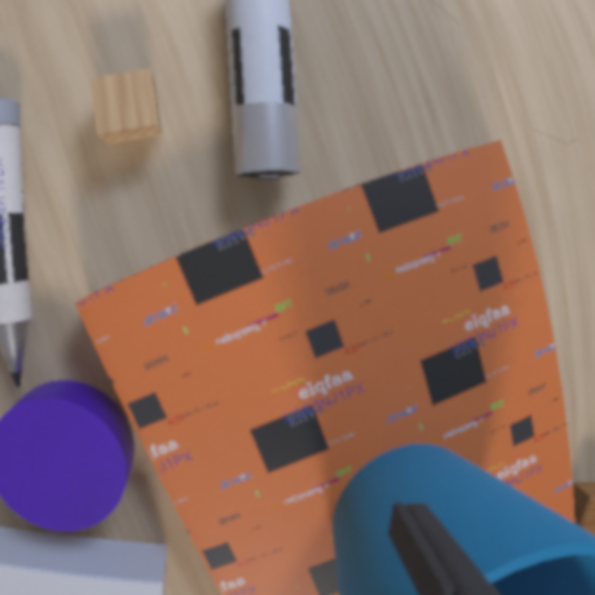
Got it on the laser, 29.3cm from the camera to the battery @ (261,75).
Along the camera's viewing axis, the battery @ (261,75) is 29.3cm out.
